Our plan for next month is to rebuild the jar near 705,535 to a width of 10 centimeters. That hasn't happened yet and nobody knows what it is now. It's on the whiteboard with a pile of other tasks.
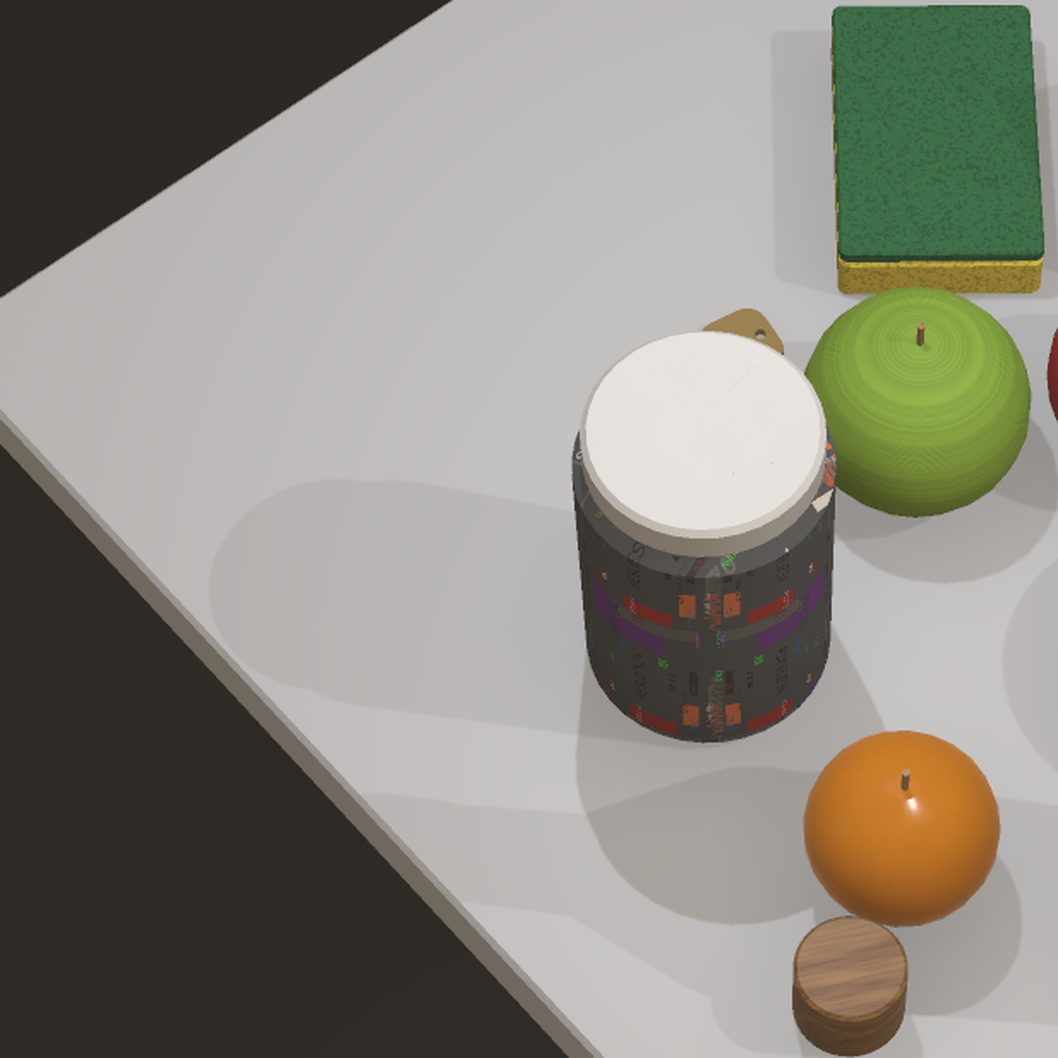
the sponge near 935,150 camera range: 132.1 centimeters
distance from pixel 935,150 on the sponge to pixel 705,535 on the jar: 26.5 centimeters
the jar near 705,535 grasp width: 8 centimeters
